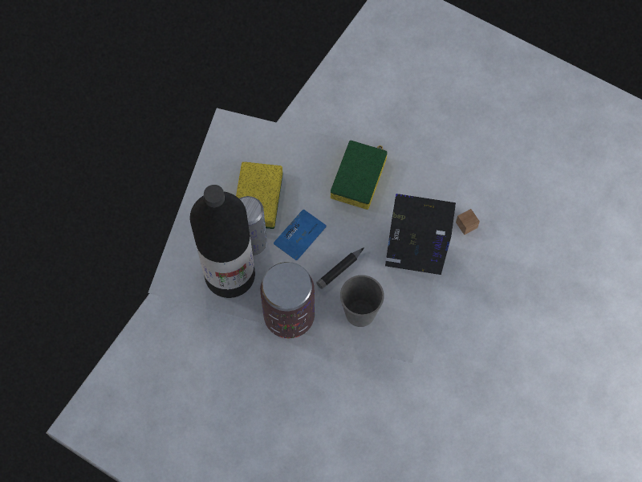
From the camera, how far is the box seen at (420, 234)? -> 174 cm
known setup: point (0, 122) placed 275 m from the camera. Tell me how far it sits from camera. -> It looks closer to 275 cm, so I'd double-check that 275 m.
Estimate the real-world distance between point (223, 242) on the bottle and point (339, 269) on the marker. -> 29 cm
